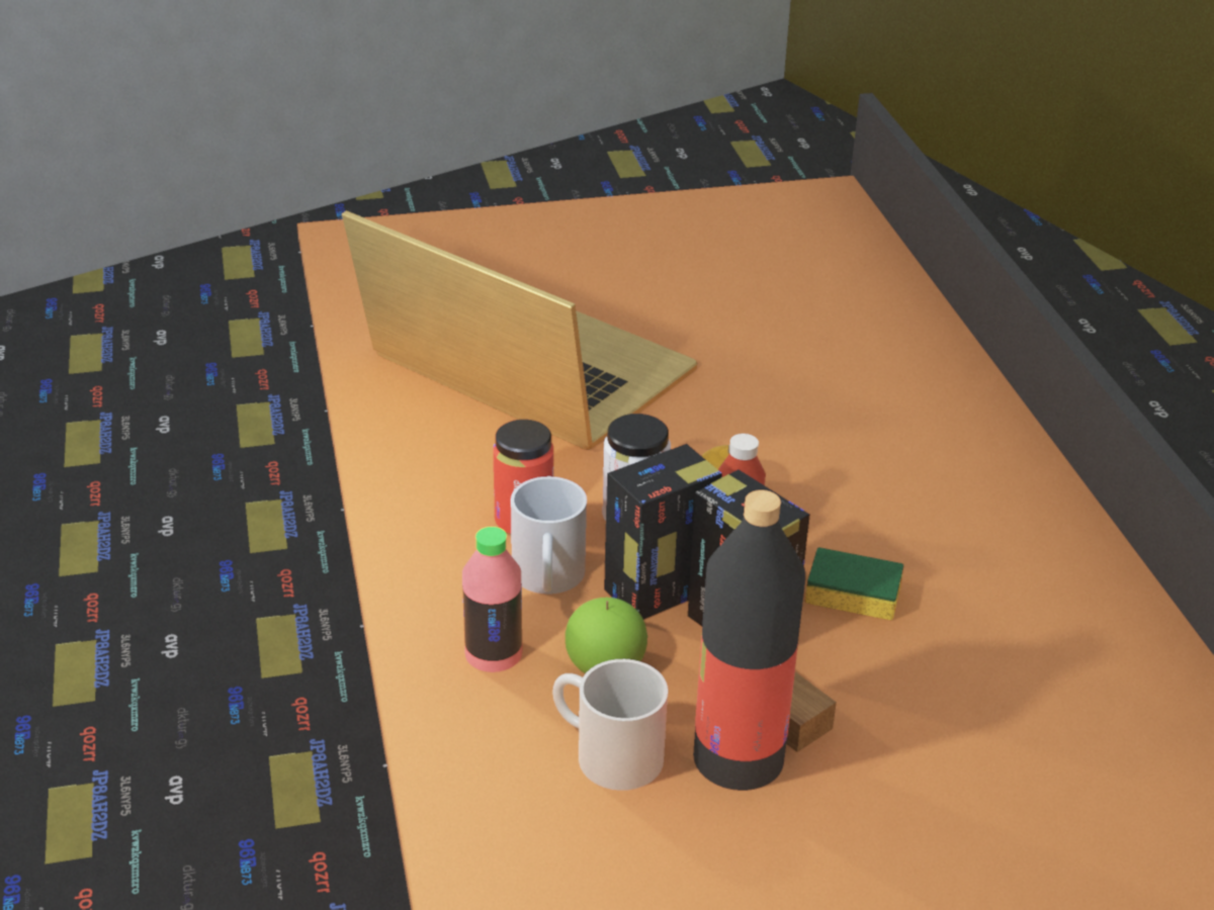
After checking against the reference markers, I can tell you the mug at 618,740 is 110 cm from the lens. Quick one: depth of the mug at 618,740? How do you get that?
Distance from the camera ≈ 110.0 cm (your figure)
No estimate is needed, so the answer is 110.0 cm.
